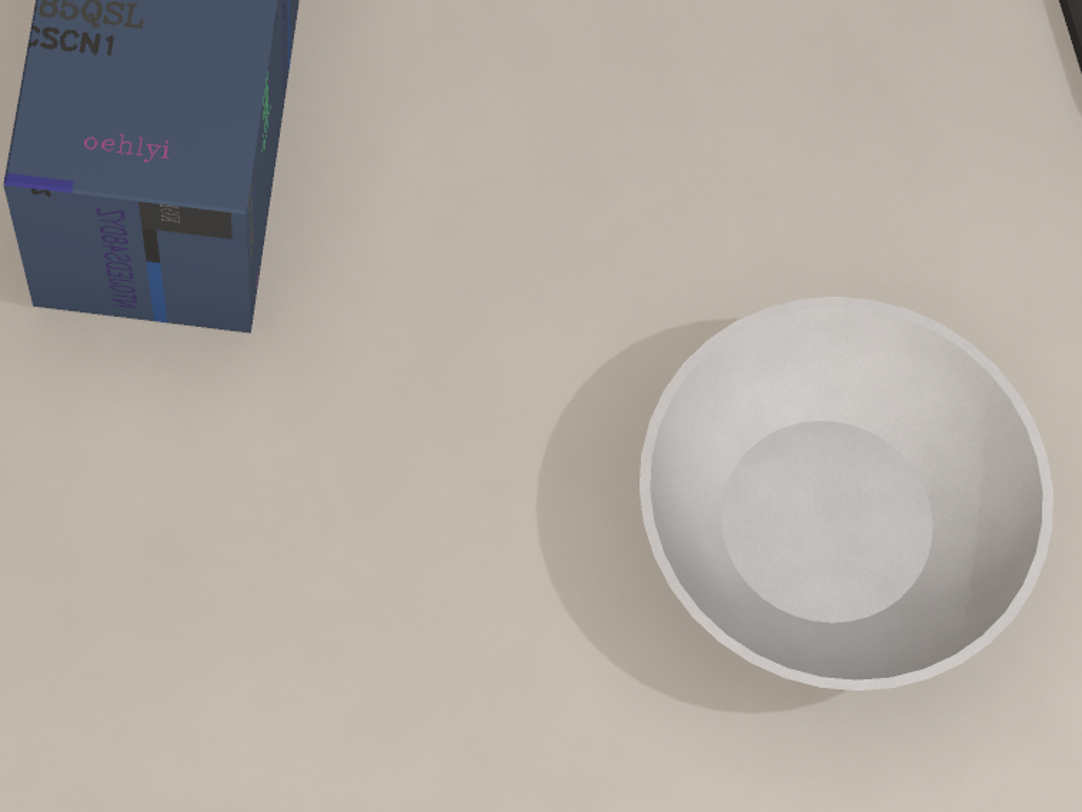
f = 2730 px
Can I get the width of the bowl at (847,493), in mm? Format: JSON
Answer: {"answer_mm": 115}
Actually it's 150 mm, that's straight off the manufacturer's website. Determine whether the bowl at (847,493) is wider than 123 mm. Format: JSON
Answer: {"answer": true}
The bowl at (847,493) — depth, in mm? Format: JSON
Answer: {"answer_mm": 1032}
